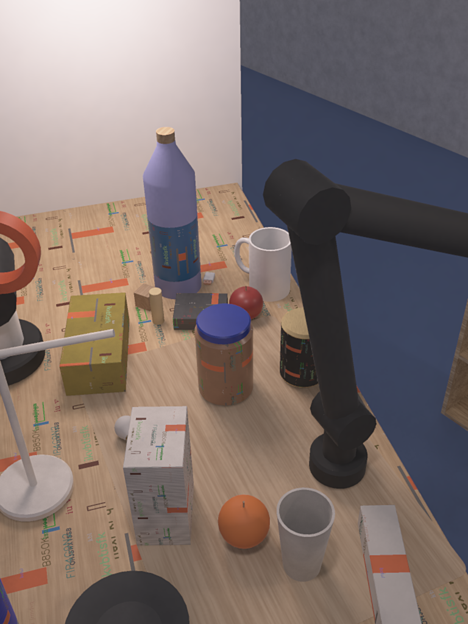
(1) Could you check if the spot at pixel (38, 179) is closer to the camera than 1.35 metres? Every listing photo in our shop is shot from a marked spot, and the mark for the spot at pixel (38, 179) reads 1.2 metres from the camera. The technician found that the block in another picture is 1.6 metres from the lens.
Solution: Yes
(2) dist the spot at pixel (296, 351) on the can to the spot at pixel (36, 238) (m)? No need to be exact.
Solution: 0.34
